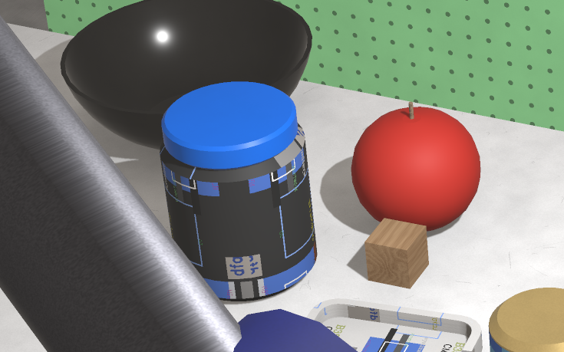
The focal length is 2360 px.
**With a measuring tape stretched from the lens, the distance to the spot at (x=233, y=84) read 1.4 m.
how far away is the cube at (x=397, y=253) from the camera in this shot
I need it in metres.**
1.38

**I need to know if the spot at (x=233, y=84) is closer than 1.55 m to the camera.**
Yep.

